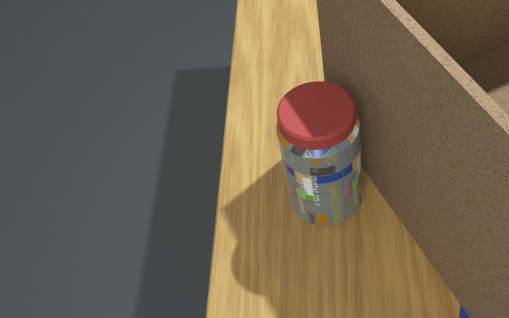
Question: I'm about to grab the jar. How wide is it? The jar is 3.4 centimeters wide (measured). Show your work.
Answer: Actual size = 3.4 cm (given)
There's nothing to calculate: the width is 3.4 cm.
